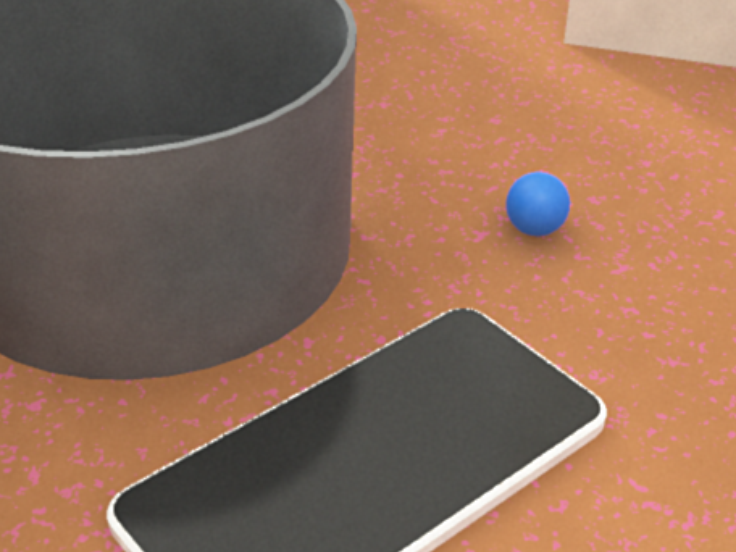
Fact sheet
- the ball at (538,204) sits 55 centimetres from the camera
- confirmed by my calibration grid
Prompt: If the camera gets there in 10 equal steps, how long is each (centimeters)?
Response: 5.5 cm

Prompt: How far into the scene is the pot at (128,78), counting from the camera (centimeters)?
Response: 61.4 cm

